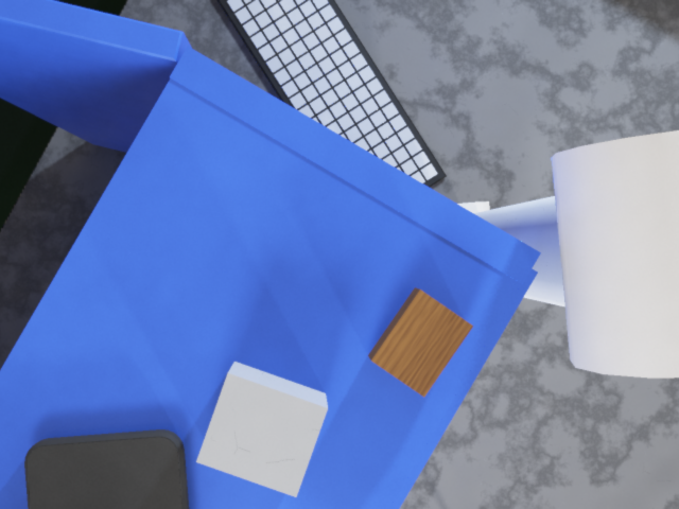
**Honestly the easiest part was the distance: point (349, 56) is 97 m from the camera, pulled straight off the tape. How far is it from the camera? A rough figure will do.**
That 97 m doesn't fit this picture. I'd estimate 97 centimetres.

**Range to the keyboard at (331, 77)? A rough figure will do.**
approximately 97 centimetres

